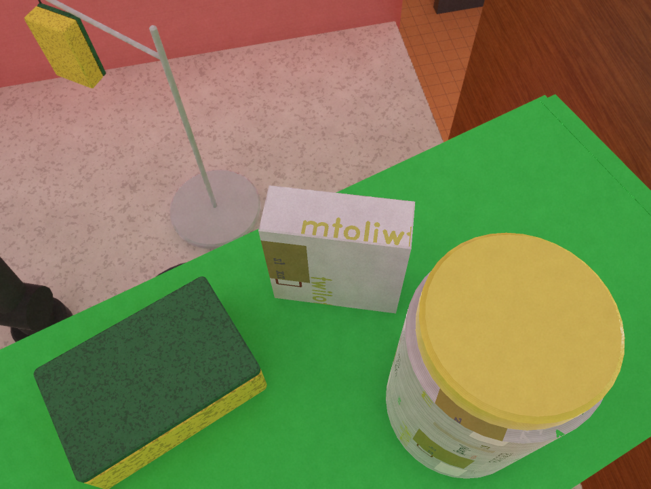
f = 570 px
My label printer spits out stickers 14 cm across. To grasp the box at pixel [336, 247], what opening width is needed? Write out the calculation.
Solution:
Depth ≈ 28.7 cm
Opposite edges: (261, 241), (408, 257)
Apparent size = √((408 - 261)² + (257 - 241)²) = 148 px
Actual size = depth × apparent size / focal length = 28.7 × 148 / 570 = 7.5 cm
